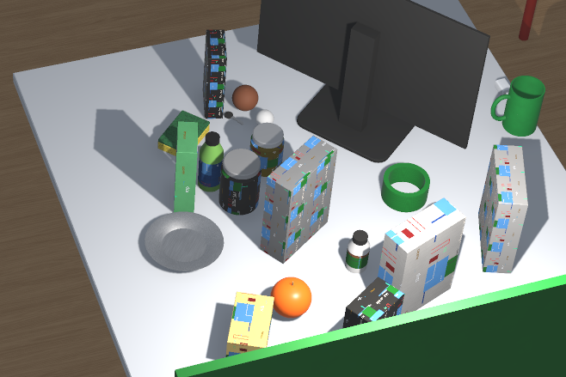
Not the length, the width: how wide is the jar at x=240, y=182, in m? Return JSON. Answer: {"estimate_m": 0.08}
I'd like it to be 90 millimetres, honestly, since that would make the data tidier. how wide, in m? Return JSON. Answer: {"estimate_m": 0.08}
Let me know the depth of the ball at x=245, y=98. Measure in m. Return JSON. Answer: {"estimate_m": 4.02}
